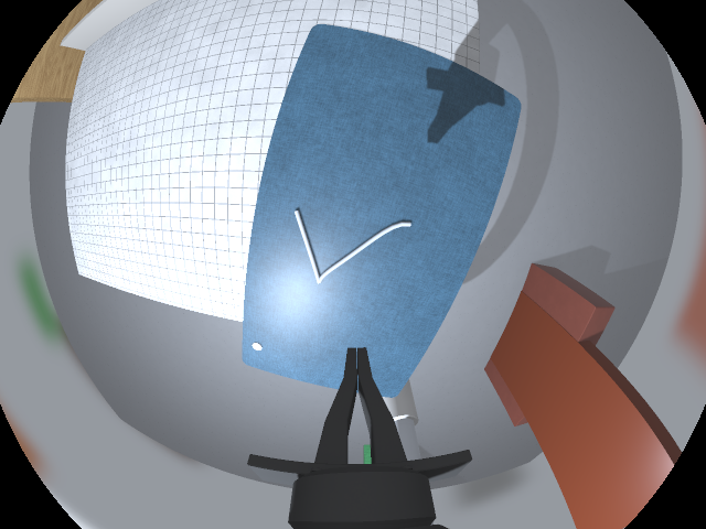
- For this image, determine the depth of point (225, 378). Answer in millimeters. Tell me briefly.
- Depth: 1481 millimetres.
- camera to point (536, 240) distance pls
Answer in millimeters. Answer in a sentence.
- It's roughly 1076 millimetres from the lens.
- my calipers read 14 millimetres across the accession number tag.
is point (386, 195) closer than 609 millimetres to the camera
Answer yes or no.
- Yes
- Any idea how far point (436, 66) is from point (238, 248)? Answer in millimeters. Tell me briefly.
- 437 millimetres
